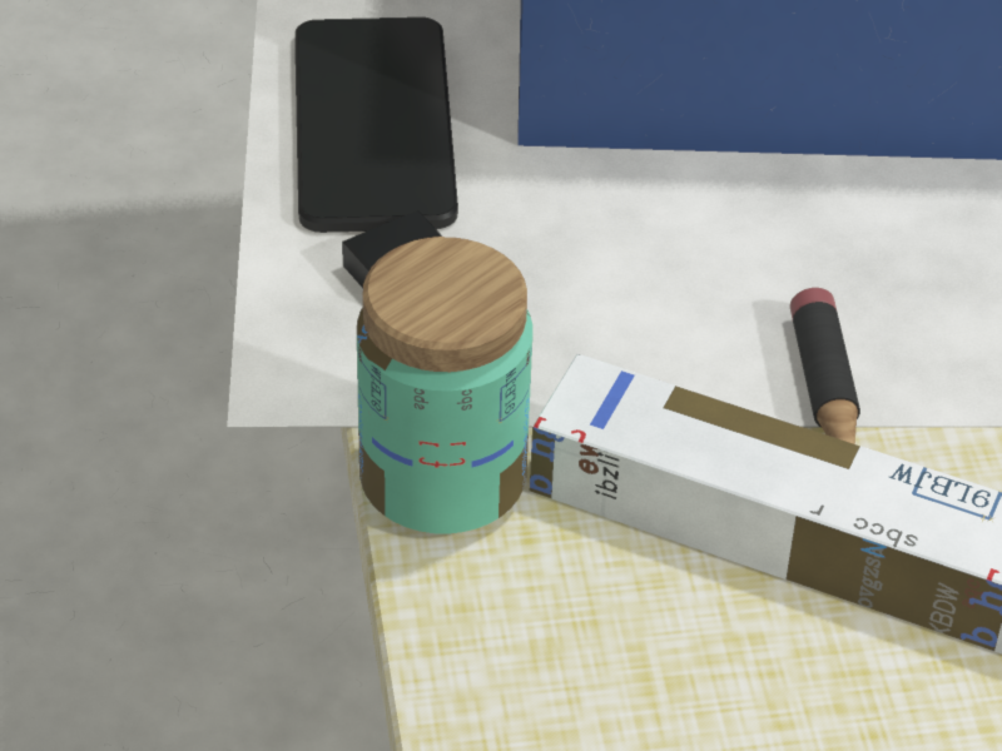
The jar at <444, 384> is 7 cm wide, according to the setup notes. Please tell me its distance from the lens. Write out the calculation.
Actual span ≈ 7.0 cm (given)
Endpoints: (357, 384), (530, 384)
Span in the image = 530 − 357 = 173 px
Focal length ≈ 2580 px
Distance = focal length × actual span / span in the image = 2580 × 7.0 / 173 = 104.4 cm
